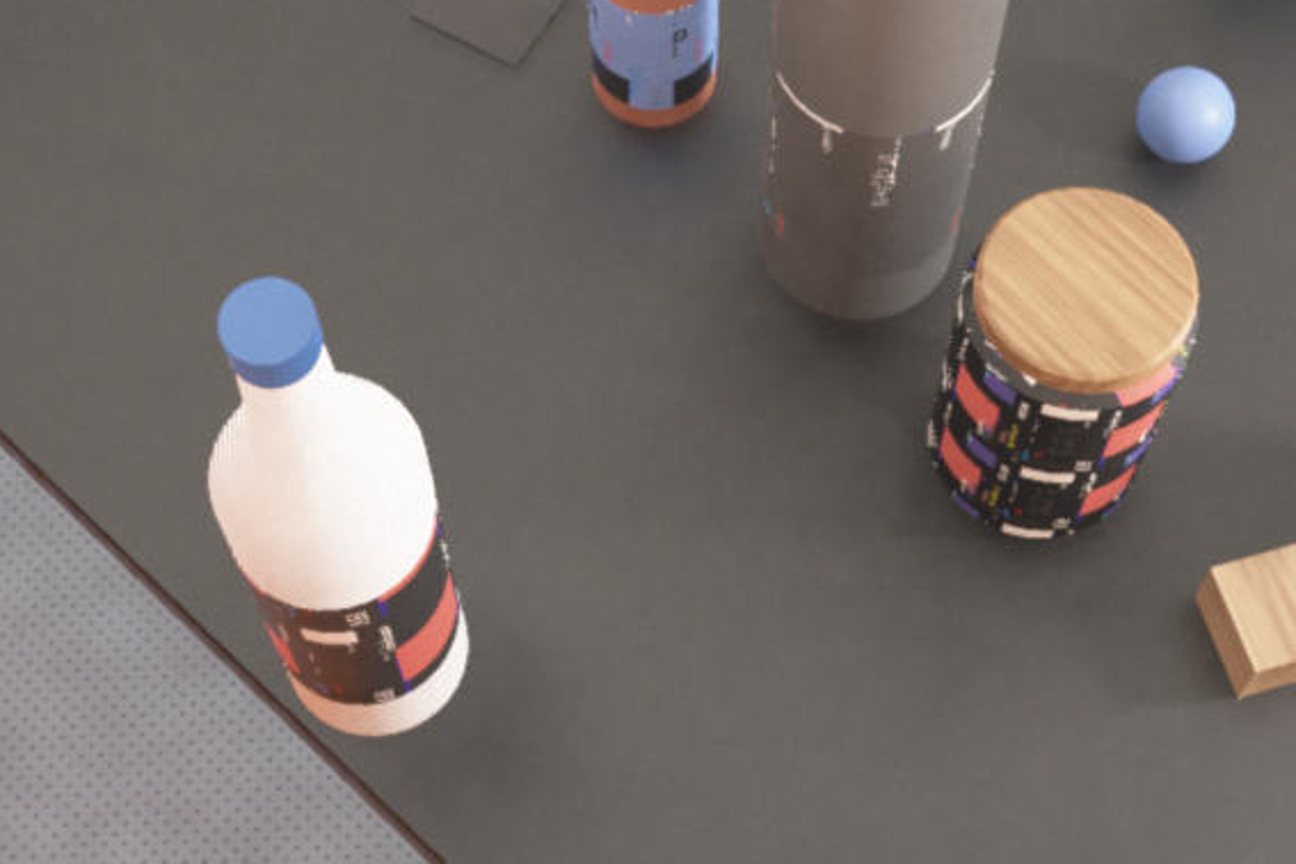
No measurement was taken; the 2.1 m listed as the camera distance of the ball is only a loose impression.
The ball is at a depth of 1.04 m.
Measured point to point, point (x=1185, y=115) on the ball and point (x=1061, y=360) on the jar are 0.23 m apart.
